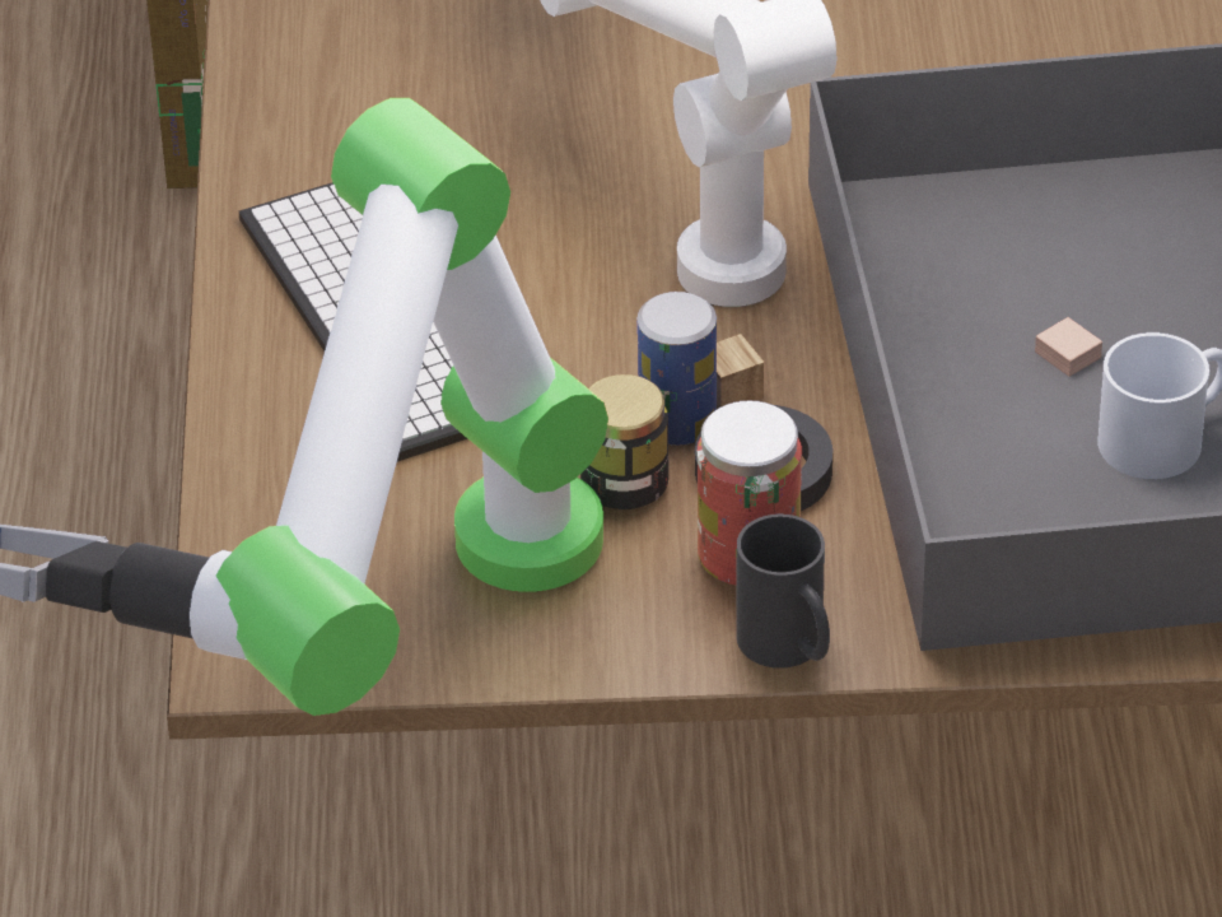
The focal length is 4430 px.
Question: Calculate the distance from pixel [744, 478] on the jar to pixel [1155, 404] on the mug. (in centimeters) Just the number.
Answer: 36

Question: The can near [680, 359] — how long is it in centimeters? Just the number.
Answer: 13

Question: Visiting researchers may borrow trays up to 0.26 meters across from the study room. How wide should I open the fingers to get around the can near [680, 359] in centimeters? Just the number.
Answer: 6

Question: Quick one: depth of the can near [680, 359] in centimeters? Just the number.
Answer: 368

